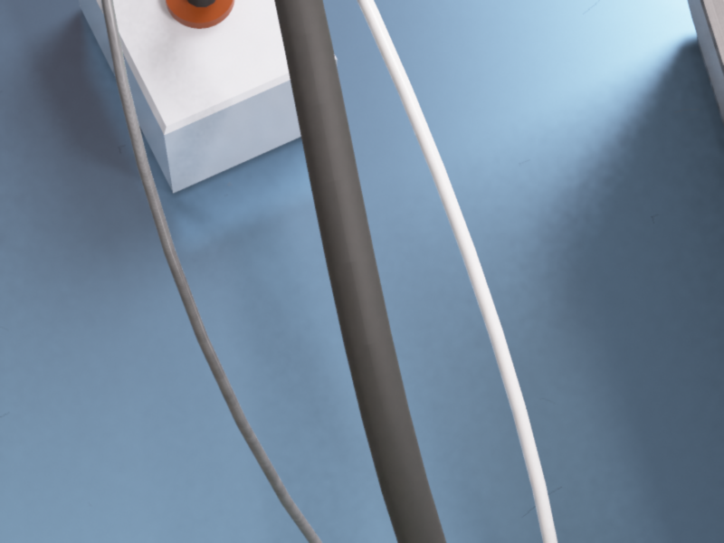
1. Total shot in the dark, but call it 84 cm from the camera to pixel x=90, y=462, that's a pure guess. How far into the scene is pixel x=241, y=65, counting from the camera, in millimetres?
1004 mm.
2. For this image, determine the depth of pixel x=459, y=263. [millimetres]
1042 mm.
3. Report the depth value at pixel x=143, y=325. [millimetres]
1033 mm.
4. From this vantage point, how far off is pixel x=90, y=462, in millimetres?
1013 mm.
